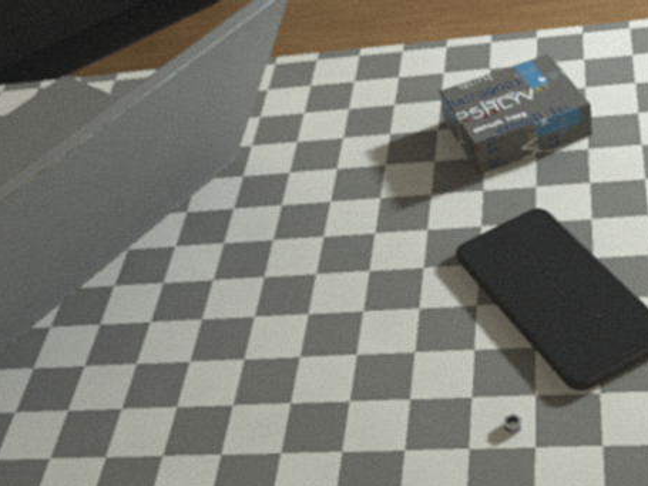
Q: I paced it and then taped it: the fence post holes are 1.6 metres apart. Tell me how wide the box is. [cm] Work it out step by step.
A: Distance ≈ 74.7 cm
Opposite edges: (452, 134), (579, 91)
Apparent span = √((579 − 452)² + (134 − 91)²) = 134 px
Focal length ≈ 1030 px
Real span = distance × apparent span / focal length = 74.7 × 134 / 1030 = 9.7 cm
